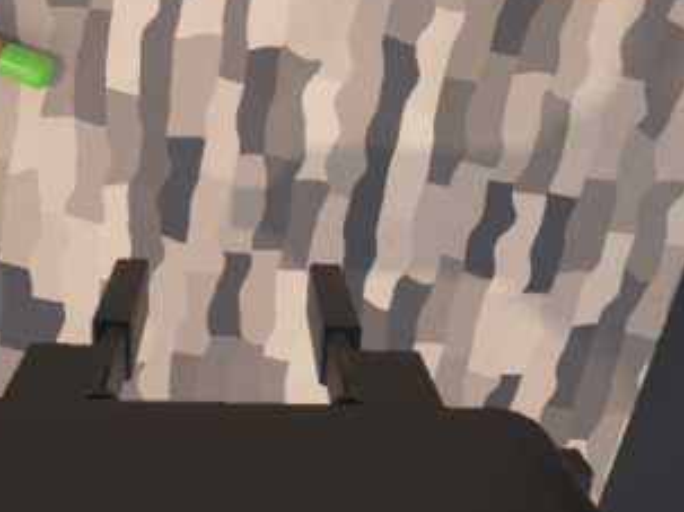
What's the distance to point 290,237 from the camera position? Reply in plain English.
The range from the camera to point 290,237 is 219 millimeters.
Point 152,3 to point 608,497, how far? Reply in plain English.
The segment joining point 152,3 and point 608,497 has a length of 1389 millimeters.
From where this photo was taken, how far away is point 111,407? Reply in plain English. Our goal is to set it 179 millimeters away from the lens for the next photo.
Measured from the camera, point 111,407 is 89 millimeters away.
